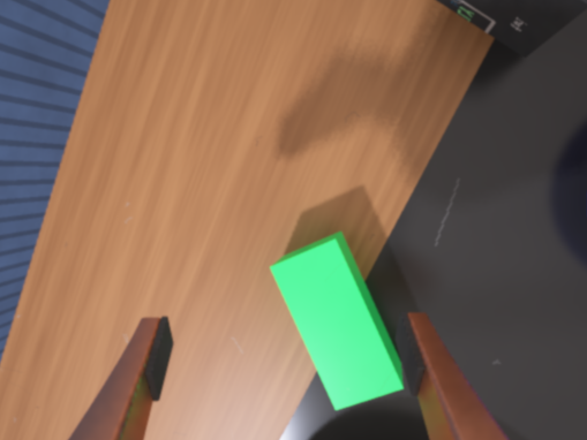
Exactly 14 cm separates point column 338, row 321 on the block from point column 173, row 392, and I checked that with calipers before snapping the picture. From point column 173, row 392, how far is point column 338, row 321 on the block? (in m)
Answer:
0.14 m.
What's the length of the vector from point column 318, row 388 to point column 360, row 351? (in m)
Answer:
0.059 m.
